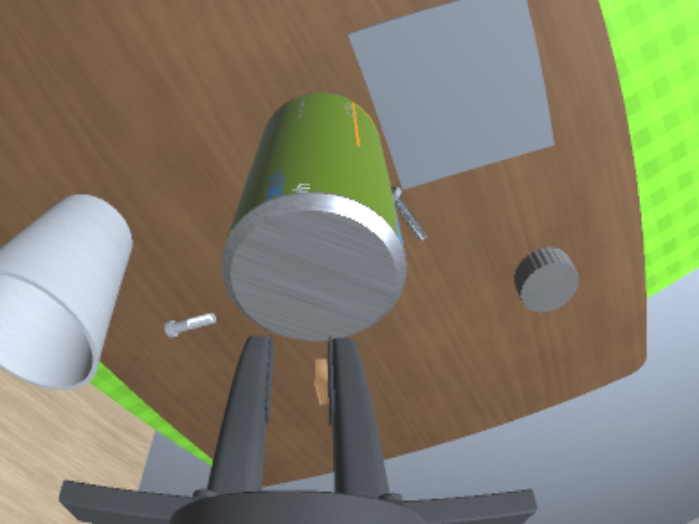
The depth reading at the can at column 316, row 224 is 15.4 centimeters.
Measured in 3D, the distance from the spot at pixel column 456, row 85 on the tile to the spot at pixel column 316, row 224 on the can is 14 centimeters.
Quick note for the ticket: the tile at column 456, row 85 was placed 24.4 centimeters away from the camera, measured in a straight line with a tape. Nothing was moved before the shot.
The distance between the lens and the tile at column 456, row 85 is 24.4 centimeters.
